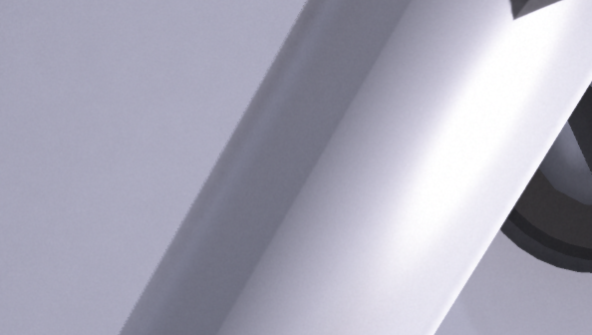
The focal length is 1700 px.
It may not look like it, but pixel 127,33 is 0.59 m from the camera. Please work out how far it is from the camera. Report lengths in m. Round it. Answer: 0.59 m
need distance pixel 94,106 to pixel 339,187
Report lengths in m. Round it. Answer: 0.32 m
